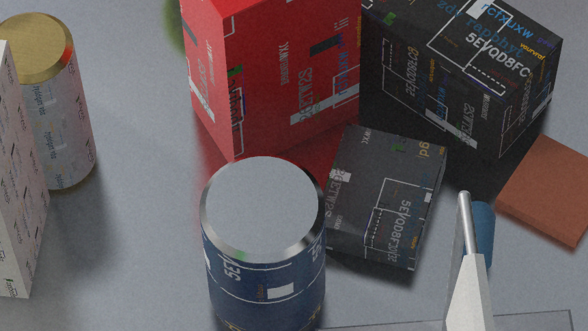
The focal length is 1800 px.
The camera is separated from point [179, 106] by 1218 mm.
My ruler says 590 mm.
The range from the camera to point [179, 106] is 590 mm.
